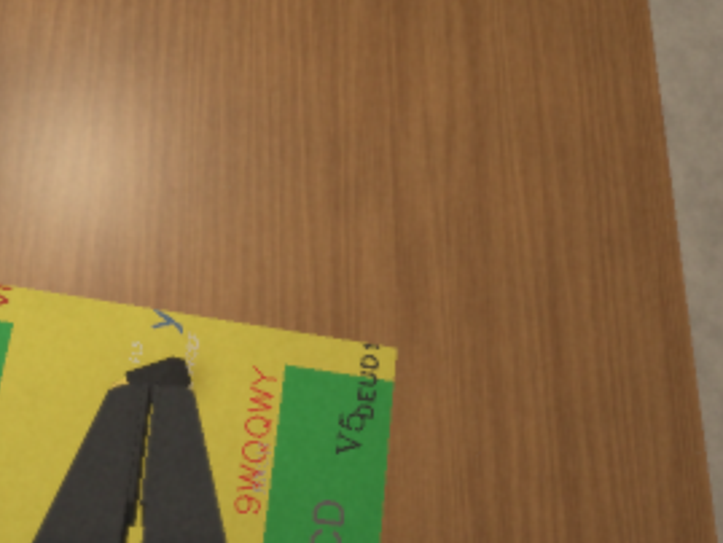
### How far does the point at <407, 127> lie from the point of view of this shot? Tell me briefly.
I'd say 0.45 m.

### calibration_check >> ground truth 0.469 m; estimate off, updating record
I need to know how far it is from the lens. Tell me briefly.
You said it's 0.469 m.

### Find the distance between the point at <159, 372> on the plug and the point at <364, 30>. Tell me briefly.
0.269 m

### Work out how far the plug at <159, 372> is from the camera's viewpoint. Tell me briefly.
It's 0.378 m away.

